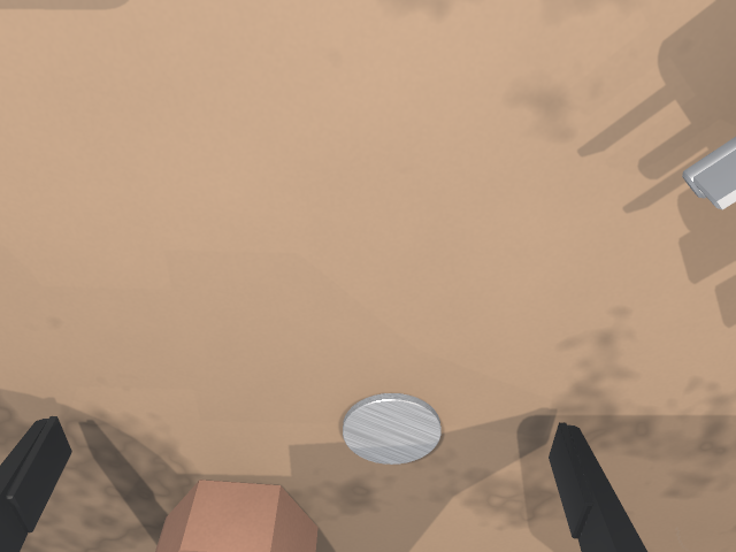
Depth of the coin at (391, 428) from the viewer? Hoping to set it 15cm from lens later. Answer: 12.2cm
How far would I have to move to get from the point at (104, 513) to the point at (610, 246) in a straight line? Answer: 13cm
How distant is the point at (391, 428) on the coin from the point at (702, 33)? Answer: 8.6cm
